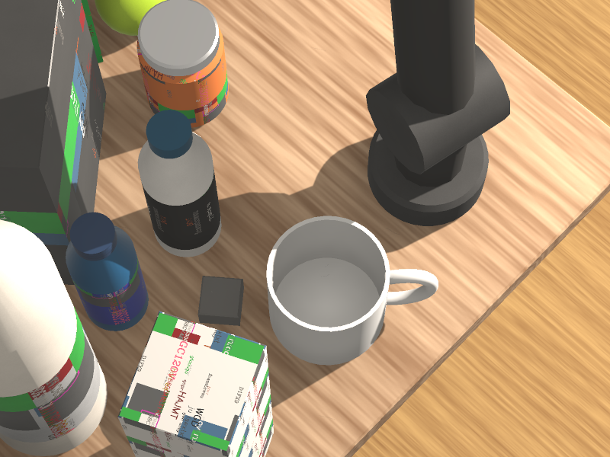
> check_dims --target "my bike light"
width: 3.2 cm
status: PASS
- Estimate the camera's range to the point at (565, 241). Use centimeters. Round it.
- Approx. 209 cm
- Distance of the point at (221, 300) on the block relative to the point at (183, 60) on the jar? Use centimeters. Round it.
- Approx. 18 cm
